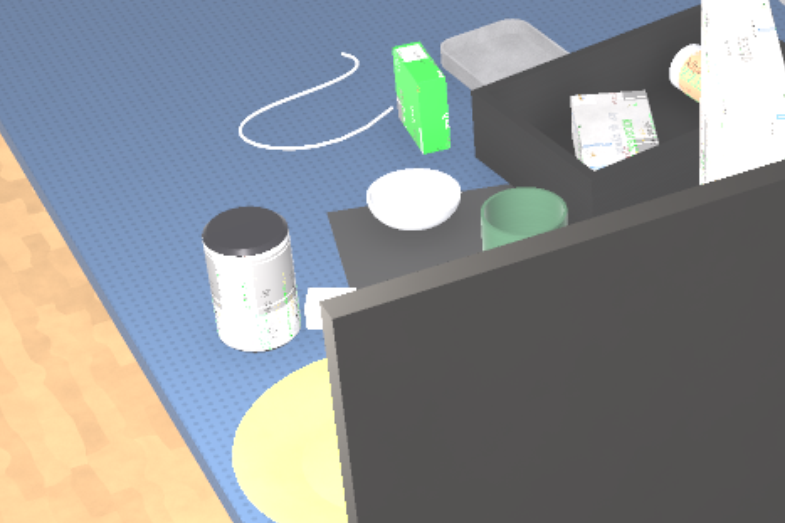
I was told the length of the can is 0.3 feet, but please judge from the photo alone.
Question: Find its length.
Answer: 0.4 feet

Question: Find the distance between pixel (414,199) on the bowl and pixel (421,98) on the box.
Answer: 0.3 feet

